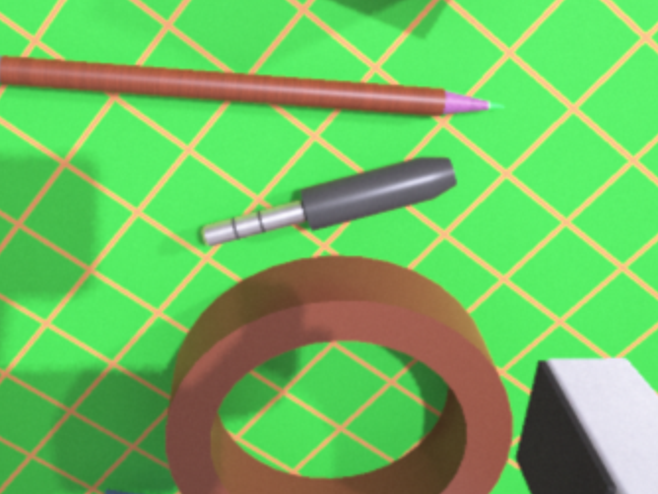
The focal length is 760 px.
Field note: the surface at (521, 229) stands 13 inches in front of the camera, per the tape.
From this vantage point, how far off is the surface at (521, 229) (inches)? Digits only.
13
